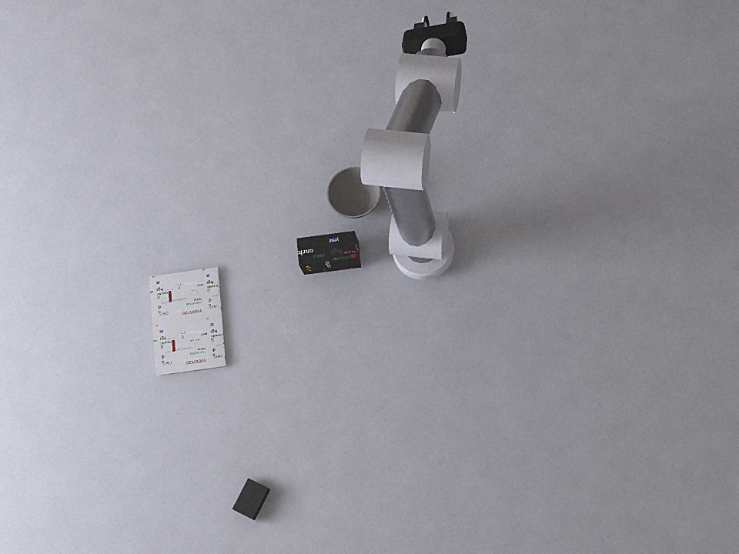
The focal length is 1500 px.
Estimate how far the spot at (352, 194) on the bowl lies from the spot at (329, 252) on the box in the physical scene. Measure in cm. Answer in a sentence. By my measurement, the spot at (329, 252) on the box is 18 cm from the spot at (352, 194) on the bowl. Going straight from the spot at (329, 252) on the box to the spot at (352, 194) on the bowl covers 18 cm.
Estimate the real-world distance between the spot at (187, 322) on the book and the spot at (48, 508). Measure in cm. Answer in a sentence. The segment joining the spot at (187, 322) on the book and the spot at (48, 508) has a length of 50 cm.
